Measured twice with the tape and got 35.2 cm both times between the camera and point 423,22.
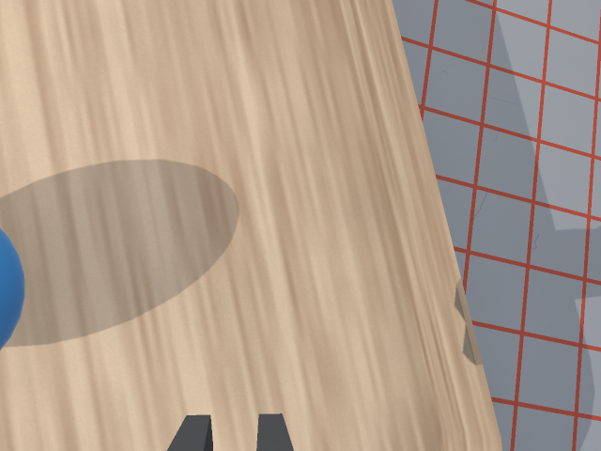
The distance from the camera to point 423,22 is 35.2 cm.
